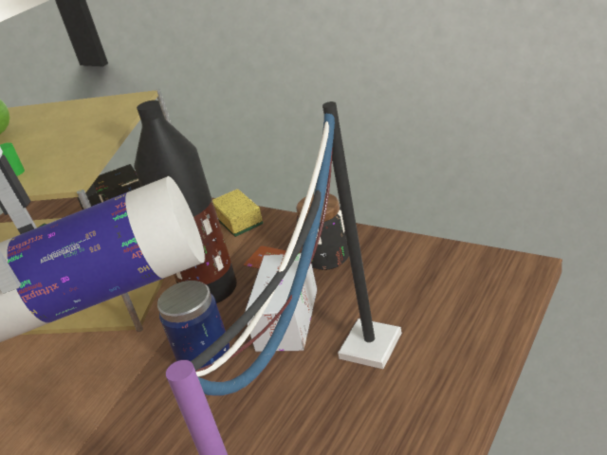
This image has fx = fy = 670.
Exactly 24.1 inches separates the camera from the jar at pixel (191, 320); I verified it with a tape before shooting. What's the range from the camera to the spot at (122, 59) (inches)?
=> 118.9 inches from the camera.
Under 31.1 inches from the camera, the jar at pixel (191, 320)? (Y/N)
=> Y.
